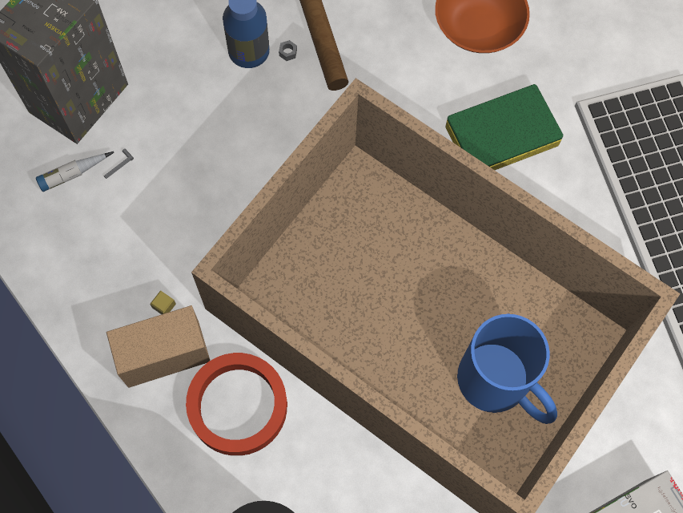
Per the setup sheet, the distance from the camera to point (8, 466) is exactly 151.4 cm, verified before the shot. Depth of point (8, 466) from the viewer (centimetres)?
151.4 cm

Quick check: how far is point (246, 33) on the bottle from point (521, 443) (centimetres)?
43.9 cm

